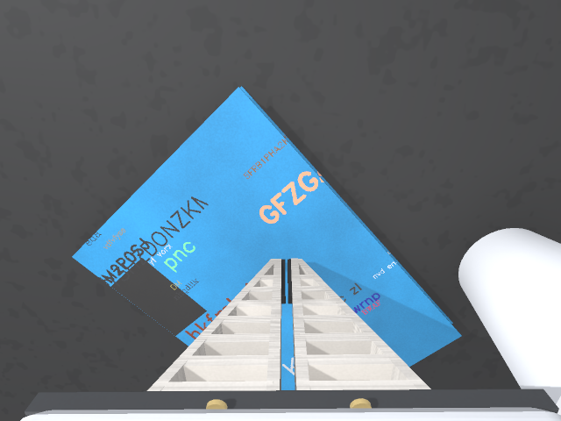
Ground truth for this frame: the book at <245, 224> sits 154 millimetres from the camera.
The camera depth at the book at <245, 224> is 154 millimetres.
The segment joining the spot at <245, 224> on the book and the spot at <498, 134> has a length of 122 millimetres.
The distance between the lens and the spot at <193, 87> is 142 millimetres.
